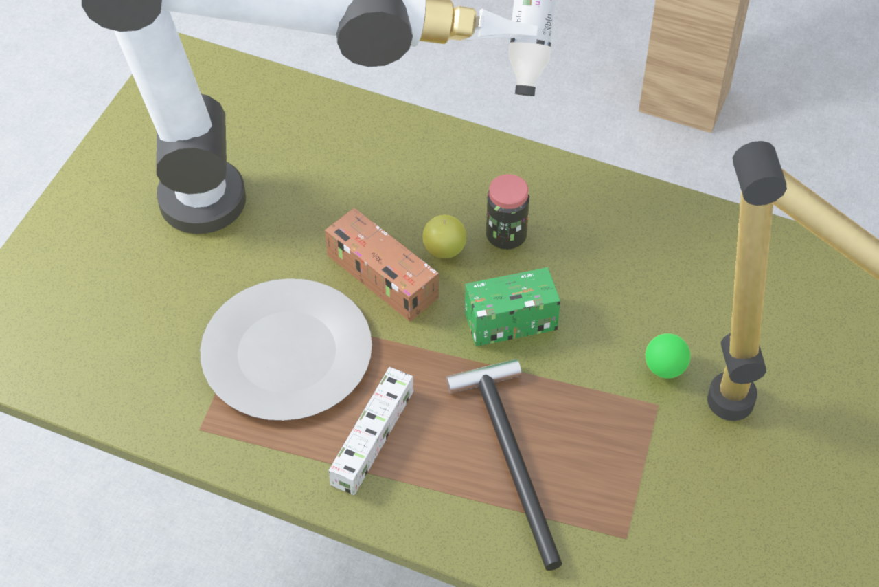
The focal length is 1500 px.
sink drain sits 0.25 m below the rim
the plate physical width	0.26 m
